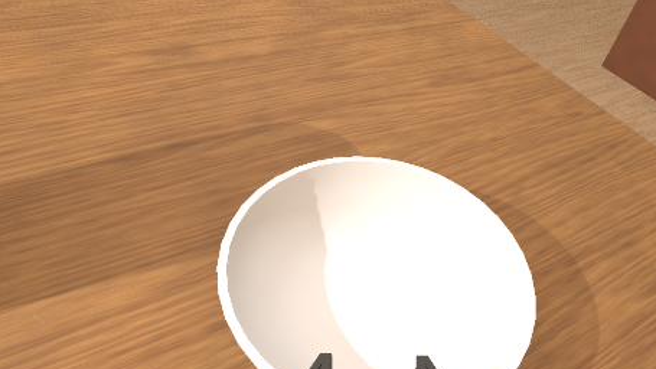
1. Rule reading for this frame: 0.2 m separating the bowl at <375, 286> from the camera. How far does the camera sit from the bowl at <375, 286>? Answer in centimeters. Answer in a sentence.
The distance between the lens and the bowl at <375, 286> is 20cm.
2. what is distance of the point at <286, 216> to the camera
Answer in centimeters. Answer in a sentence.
Relative to the camera, the point at <286, 216> sits at a depth of 20.6cm.
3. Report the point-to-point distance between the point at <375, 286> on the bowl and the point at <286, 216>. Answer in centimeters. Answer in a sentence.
Measured in 3D, the distance from the point at <375, 286> on the bowl to the point at <286, 216> is 4.8cm.
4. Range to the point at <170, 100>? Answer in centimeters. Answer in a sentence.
The camera sees the point at <170, 100> at a depth of 28.7cm.
